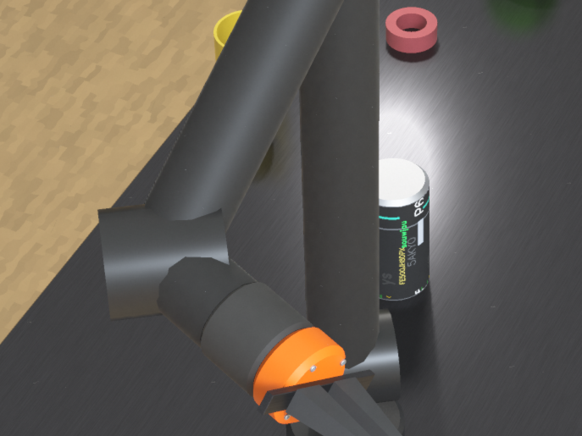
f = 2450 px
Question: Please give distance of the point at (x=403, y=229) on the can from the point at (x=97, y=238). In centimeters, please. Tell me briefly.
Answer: About 32 centimeters, straight-line.

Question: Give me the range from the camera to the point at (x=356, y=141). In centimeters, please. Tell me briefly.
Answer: 182 centimeters, roughly.

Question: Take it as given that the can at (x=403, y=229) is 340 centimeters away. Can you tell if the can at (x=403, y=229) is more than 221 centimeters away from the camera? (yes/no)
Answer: Yes

